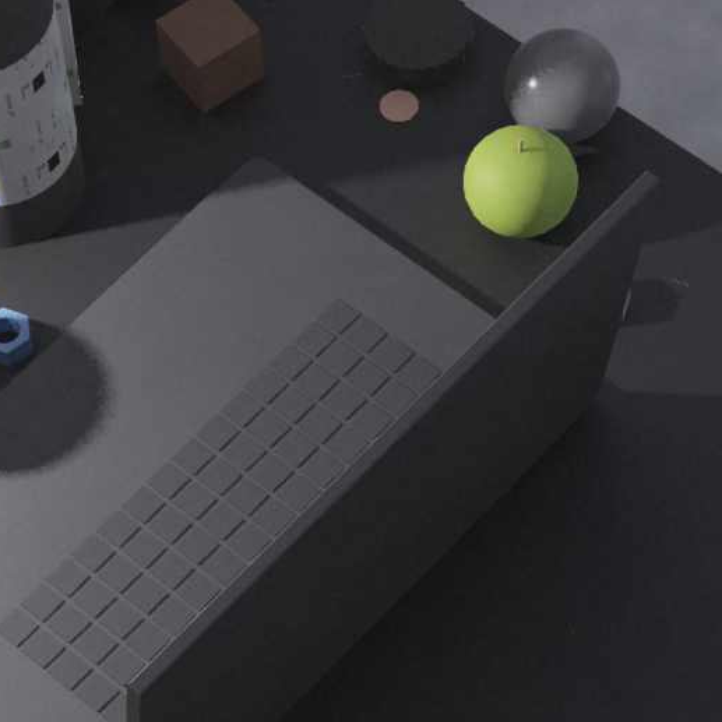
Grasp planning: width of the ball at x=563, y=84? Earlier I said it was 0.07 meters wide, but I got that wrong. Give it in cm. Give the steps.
Distance ≈ 190.4 cm
Edge pixels: (512, 60), (615, 105)
Apparent size = √((615 − 512)² + (105 − 60)²) = 112 px
Focal length ≈ 3540 px
Actual size = distance × apparent size ÷ focal length = 190.4 × 112 ÷ 3540 = 6.0 cm
